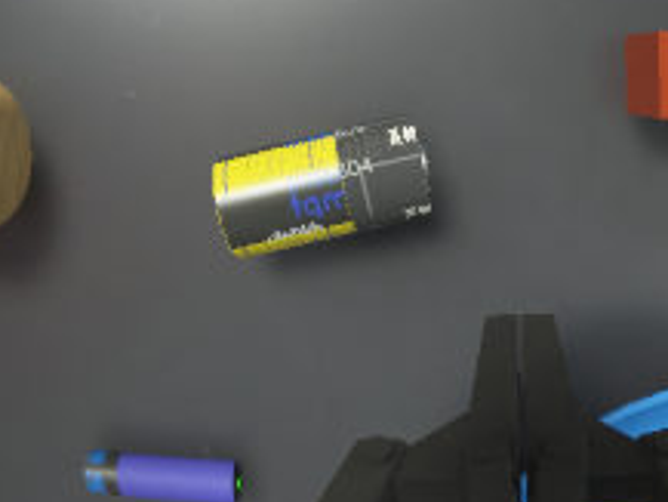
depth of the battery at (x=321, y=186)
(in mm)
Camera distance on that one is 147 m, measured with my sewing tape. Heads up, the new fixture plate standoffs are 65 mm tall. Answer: 147 m can't be right. It looks like about 147 mm.
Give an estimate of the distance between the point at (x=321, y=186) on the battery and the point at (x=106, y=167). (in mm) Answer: 70 mm
